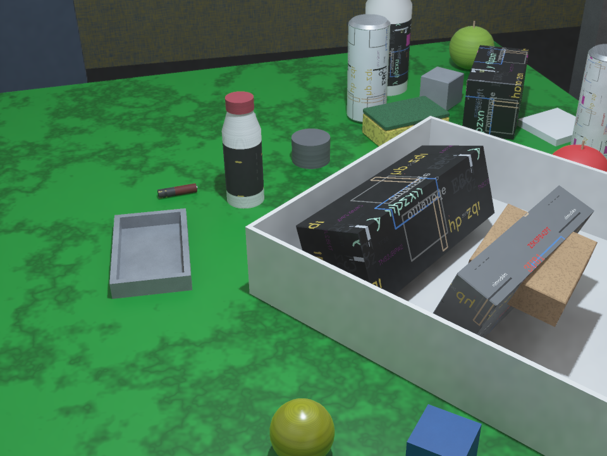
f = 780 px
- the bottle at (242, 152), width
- about 4.1 centimetres
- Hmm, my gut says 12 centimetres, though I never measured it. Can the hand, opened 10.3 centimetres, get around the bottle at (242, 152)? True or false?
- true
